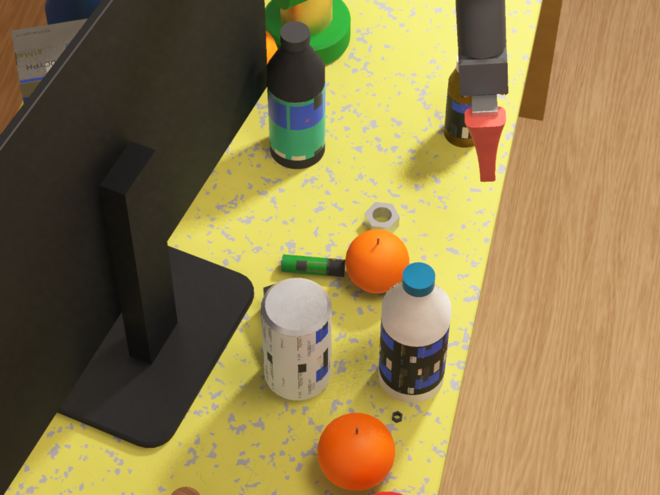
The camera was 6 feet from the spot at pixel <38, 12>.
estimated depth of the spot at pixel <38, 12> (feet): 6
